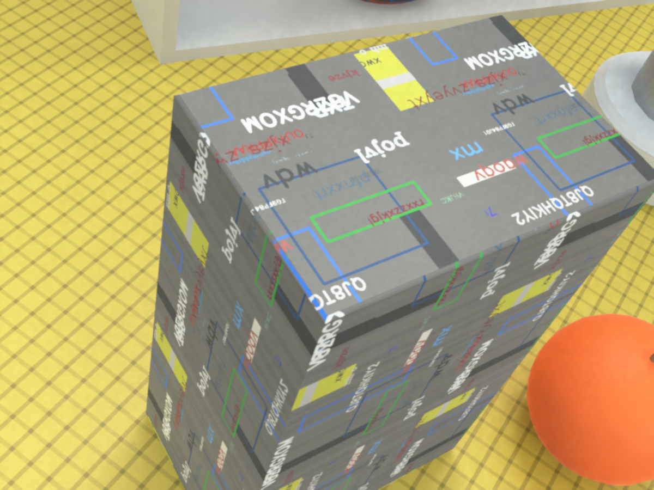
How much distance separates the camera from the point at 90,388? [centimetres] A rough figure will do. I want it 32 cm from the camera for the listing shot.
About 30 cm.
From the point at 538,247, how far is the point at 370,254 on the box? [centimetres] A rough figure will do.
About 4 cm.
